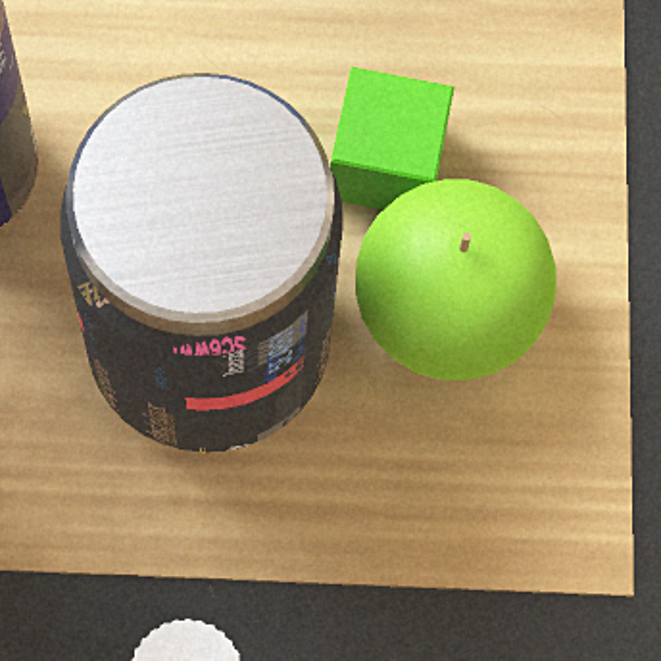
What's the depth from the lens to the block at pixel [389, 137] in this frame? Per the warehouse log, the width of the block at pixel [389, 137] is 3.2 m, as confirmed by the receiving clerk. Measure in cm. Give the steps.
3.2 m can't be right, so I'll go by the picture.
Real span ≈ 3.2 cm
Edges: (336, 131), (440, 152)
Span in pixels = √((440 − 336)² + (152 − 131)²) = 106 px
Focal length ≈ 2230 px
Depth = focal length × real span / span in pixels = 2230 × 3.2 / 106 = 67.3 cm
